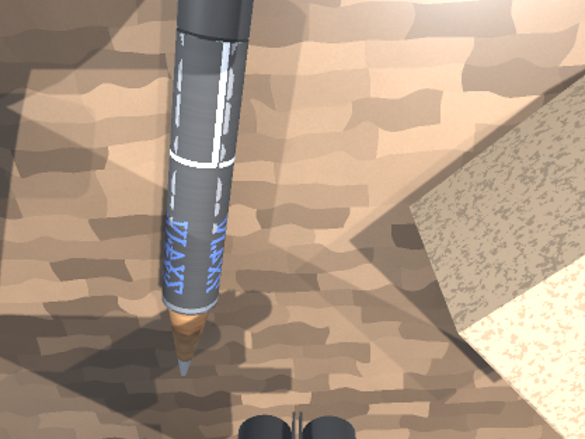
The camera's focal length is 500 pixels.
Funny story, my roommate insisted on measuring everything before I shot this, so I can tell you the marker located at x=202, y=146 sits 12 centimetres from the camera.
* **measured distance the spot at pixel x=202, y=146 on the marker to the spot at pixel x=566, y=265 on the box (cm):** 8.1
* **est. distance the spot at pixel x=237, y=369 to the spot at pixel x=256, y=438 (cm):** 8.4
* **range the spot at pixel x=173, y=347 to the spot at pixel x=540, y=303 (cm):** 12.1
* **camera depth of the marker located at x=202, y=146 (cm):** 12
